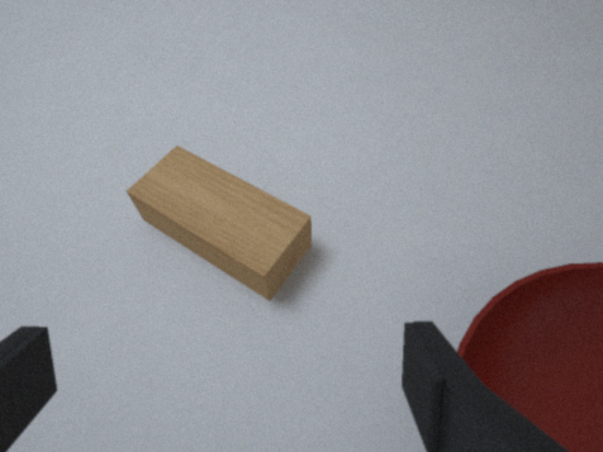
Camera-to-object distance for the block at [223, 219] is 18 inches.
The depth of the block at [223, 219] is 18 inches.
